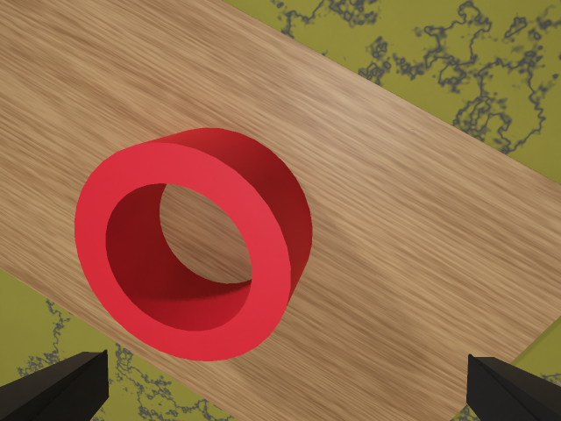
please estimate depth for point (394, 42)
17.4 cm

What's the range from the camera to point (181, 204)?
22.9 cm

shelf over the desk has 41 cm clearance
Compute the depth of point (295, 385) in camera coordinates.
25 cm

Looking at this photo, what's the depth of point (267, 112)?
19.7 cm

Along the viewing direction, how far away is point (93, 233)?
19.1 cm

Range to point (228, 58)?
19.4 cm

